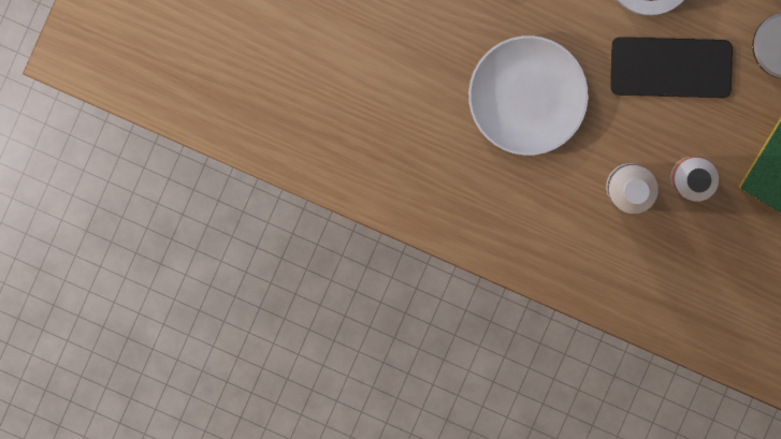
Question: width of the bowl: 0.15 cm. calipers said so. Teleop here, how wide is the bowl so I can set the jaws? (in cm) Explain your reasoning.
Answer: 0.15 cm can't be right, so I'll go by the picture.
Depth ≈ 383.9 cm
Edges: (486, 137), (570, 53)
Size in the image = √((570 - 486)² + (137 - 53)²) = 119 px
Focal length ≈ 3010 px
Physical size = depth × size in the image / focal length = 383.9 × 119 / 3010 = 15.2 cm
